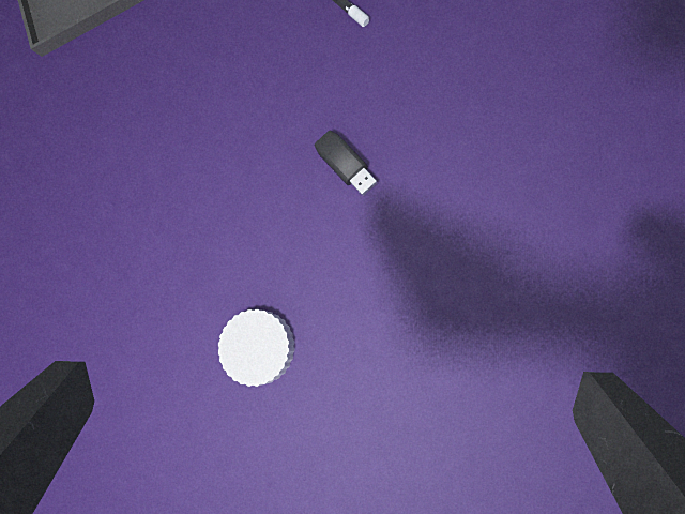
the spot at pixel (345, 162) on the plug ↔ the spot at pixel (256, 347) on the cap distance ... 0.125 metres.
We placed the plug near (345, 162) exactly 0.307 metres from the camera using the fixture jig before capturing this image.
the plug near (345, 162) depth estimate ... 0.307 metres.
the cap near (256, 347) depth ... 0.299 metres.
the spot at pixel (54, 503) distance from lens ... 0.325 metres.
